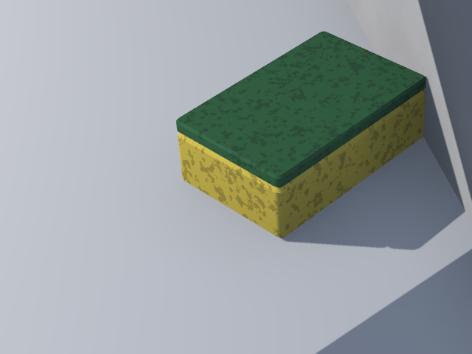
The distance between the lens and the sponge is 46.9cm.
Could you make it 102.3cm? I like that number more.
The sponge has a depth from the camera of 46.9cm.
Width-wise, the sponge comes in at 6.7cm.
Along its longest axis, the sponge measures 9.9cm.
